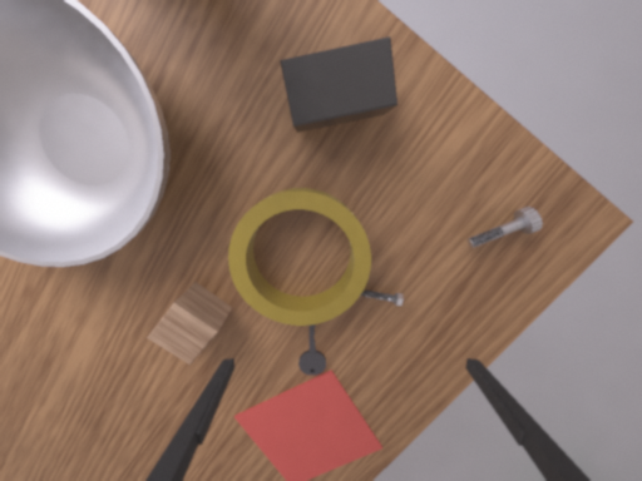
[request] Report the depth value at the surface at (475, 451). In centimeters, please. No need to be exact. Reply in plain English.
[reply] The depth is 131 cm.
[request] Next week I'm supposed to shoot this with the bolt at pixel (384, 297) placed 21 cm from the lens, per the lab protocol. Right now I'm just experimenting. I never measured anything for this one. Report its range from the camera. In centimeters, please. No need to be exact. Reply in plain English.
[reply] That's 22 cm.
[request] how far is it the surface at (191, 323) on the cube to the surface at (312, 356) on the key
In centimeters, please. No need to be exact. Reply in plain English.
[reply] Just about 10 cm.
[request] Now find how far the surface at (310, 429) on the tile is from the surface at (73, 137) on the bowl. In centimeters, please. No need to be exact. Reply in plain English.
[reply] About 30 cm.
